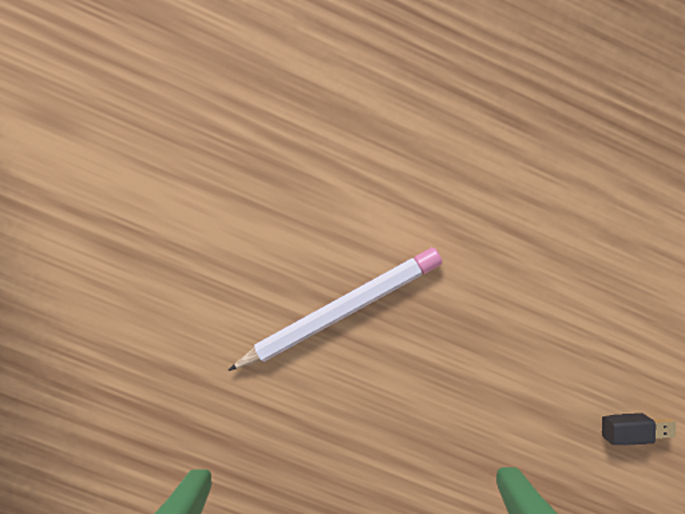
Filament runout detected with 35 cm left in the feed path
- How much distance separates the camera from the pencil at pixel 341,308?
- 26.9 cm
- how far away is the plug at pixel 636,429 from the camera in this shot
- 28 cm
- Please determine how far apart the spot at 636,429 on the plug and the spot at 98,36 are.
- 31.5 cm
